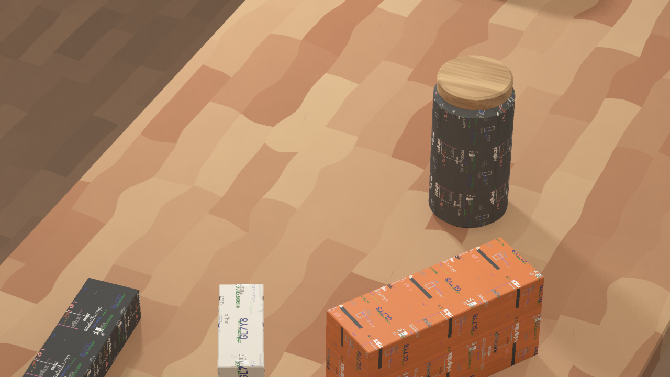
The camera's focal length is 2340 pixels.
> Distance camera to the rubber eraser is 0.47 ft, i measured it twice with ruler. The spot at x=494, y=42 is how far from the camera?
8 ft
